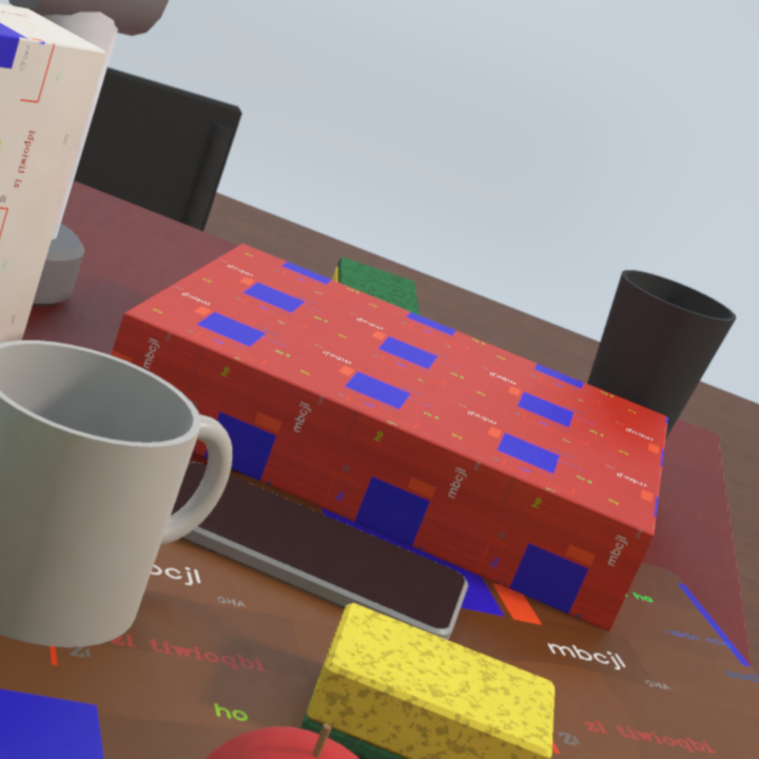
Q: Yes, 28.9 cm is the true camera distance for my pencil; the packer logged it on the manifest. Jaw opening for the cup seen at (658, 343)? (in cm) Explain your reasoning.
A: Depth ≈ 95.7 cm
Opposite edges: (607, 320), (701, 376)
Apparent span = √((701 − 607)² + (376 − 320)²) = 109 px
Focal length ≈ 1580 px
Physical span = depth × apparent span ÷ focal length = 95.7 × 109 ÷ 1580 = 6.6 cm
